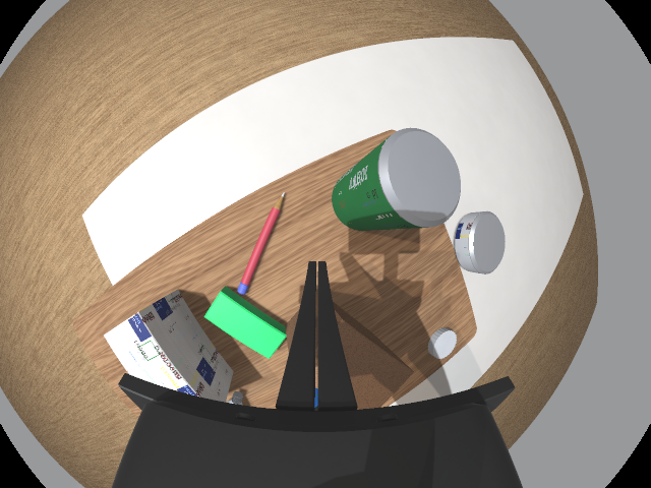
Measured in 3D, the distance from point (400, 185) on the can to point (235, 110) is 21 centimetres.
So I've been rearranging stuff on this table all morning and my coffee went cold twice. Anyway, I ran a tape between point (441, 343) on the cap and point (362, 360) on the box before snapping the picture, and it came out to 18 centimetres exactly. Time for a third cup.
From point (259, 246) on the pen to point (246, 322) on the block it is 7 centimetres.
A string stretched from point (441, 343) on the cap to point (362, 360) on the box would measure 18 centimetres.
